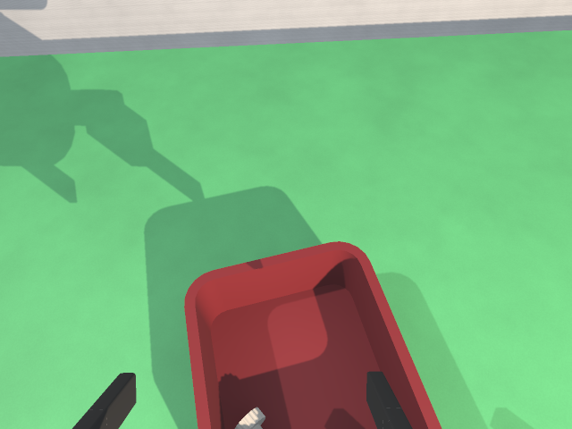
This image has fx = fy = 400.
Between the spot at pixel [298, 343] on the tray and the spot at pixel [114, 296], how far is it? 11.3 cm.
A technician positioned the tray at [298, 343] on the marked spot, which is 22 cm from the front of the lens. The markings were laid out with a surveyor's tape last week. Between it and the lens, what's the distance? 22 cm.
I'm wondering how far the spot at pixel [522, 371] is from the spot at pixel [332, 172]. 16.8 cm.
